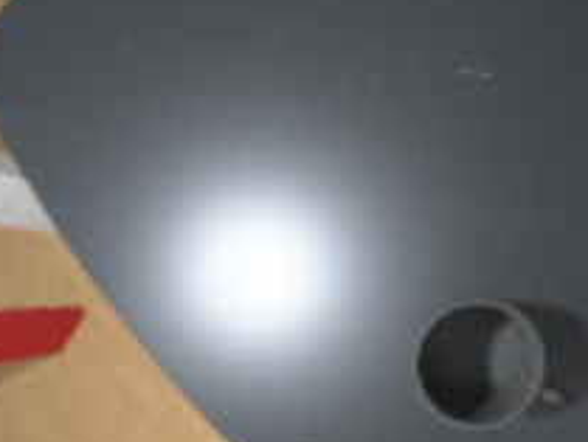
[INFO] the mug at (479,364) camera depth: 15.1 inches.
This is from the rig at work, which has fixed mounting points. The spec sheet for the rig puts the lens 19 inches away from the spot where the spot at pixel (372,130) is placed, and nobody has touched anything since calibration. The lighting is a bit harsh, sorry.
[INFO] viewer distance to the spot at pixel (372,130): 19 inches.
